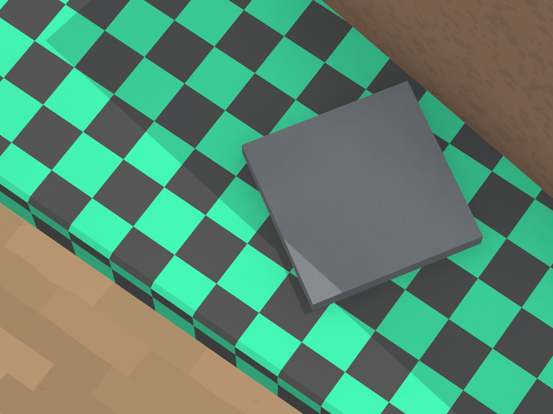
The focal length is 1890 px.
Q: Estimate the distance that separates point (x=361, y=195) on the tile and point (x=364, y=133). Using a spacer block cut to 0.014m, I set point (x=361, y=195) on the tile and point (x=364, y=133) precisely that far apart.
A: 0.014m
